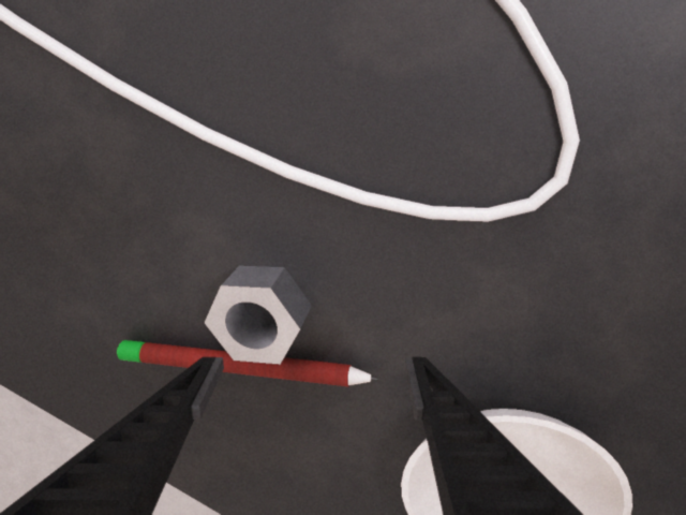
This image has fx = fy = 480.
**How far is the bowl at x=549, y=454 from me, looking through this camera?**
The camera is 23 cm from the bowl at x=549, y=454.

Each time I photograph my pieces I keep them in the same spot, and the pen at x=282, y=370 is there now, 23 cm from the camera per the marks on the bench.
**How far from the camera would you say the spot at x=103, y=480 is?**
The depth is 10 cm.

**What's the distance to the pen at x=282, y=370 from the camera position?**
23 cm, going by the figure you gave.

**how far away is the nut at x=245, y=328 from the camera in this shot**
The camera is 22 cm from the nut at x=245, y=328.

